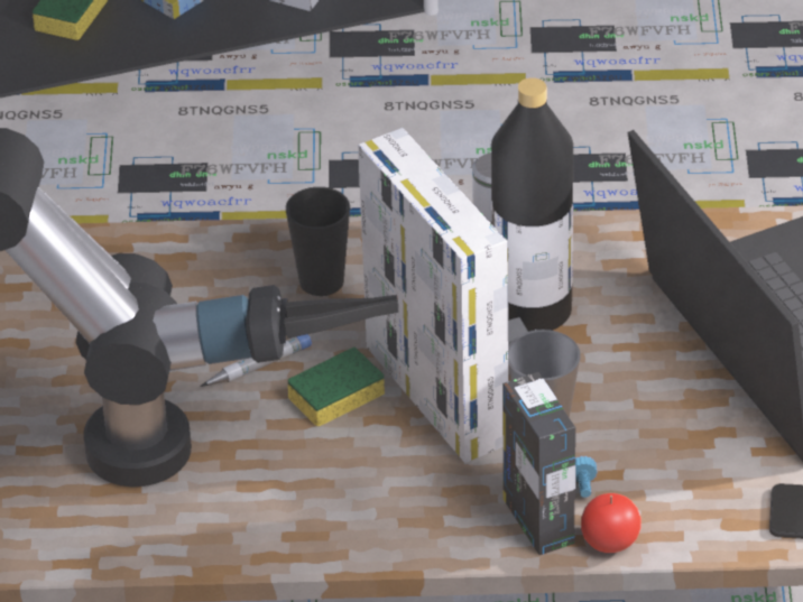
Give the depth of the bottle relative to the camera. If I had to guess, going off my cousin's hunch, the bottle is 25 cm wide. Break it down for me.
Actual size ~ 8.6 cm
Opposite edges: (491, 204), (572, 204)
Size in the image = 572 - 491 = 81 px
Focal length ~ 3650 px
Depth = focal length * actual size / size in the image = 3650 * 8.6 / 81 = 387.5 cm
